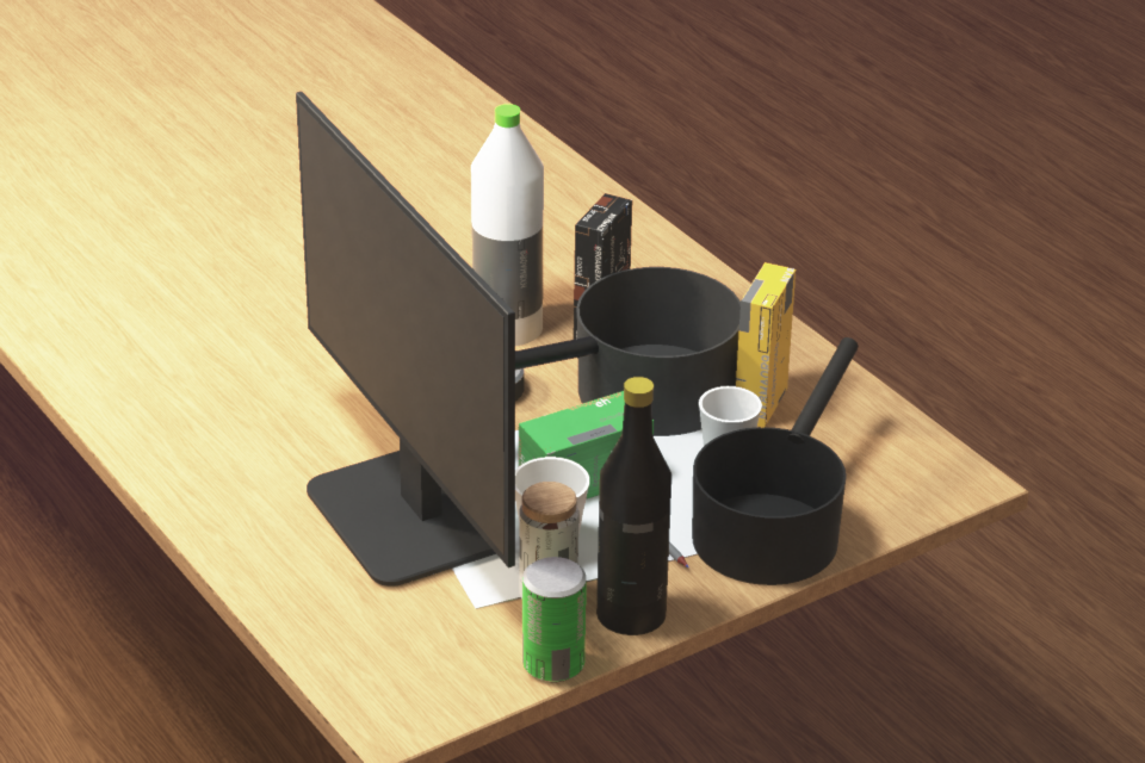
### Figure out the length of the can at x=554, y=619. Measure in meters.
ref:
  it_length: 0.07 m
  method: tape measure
0.07

